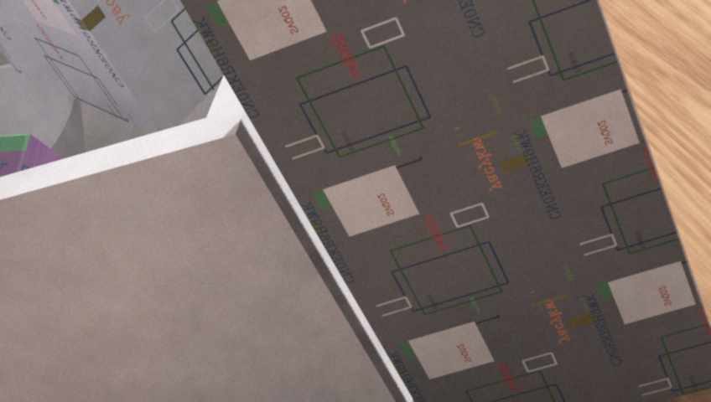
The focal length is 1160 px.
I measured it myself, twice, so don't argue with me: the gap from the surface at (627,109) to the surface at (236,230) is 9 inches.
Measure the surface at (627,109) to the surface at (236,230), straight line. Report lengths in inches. 9 inches
